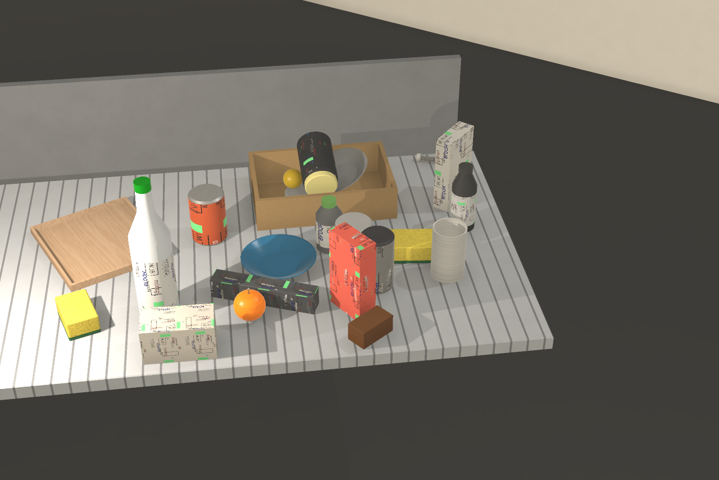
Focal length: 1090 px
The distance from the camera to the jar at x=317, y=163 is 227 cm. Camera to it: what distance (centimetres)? 227 cm
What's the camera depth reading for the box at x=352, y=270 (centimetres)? 199 cm
